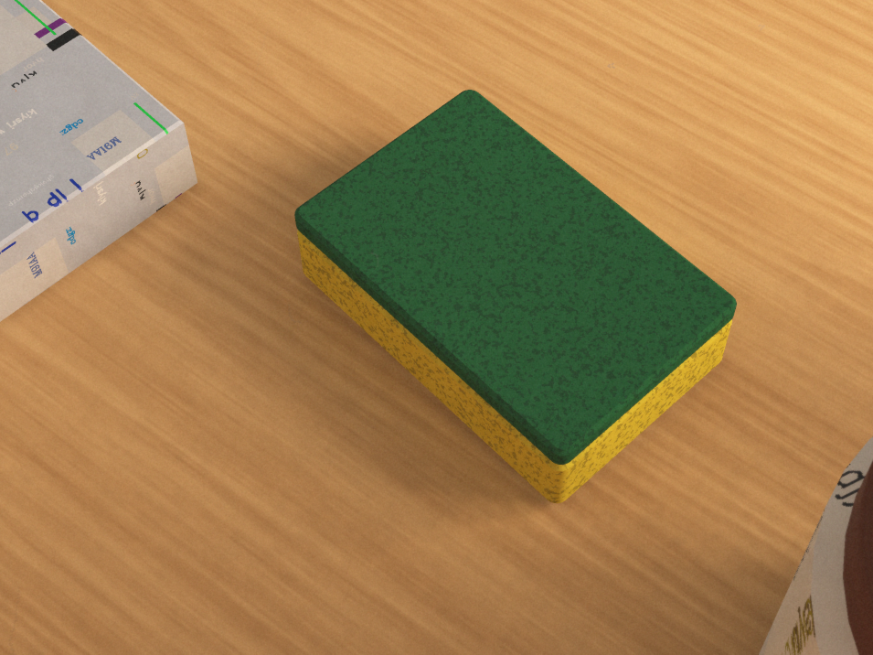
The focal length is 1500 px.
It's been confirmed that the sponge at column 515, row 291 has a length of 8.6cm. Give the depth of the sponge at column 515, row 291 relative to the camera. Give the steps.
True size = 8.6 cm (as stated)
Endpoints: (375, 153), (659, 416)
Apparent size = √((659 - 375)² + (416 - 153)²) = 387 px
Distance from the camera = focal length × true size / apparent size = 1500 × 8.6 / 387 = 33.3 cm
